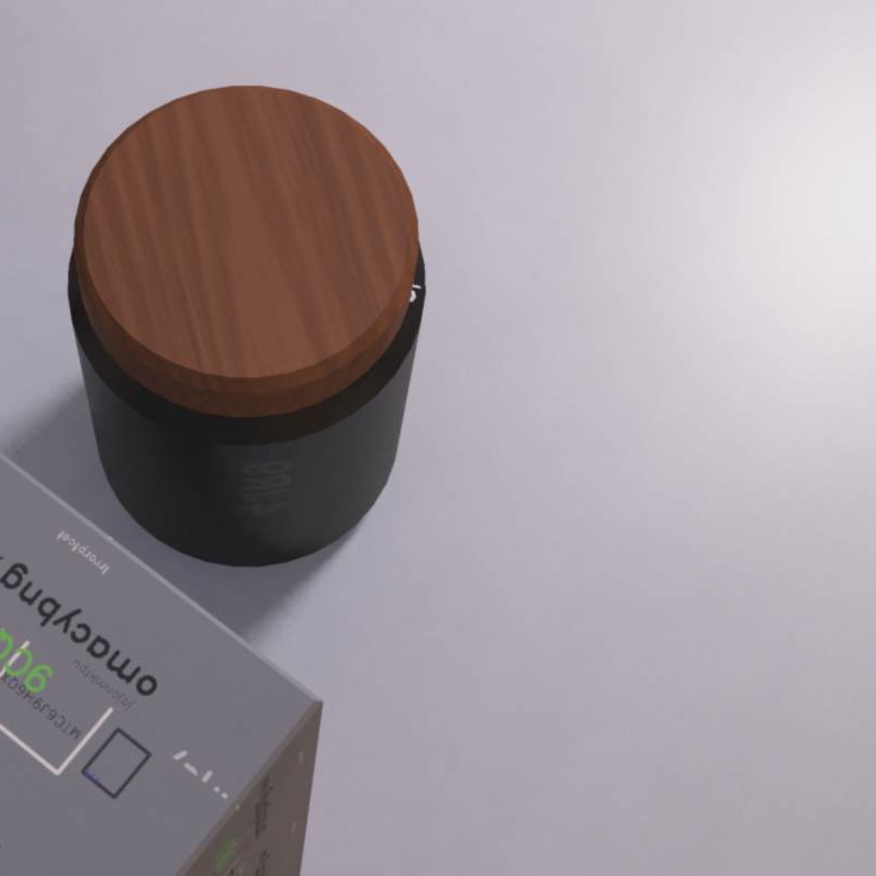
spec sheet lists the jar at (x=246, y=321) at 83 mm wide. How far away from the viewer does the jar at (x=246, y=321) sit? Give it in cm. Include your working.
Actual span ≈ 8.3 cm (given)
Opposite edges: (78, 352), (424, 298)
Span in the image = √((424 - 78)² + (352 - 298)²) = 350 px
Focal length ≈ 1940 px
Distance from the camera = focal length × actual span / span in the image = 1940 × 8.3 / 350 = 46.0 cm
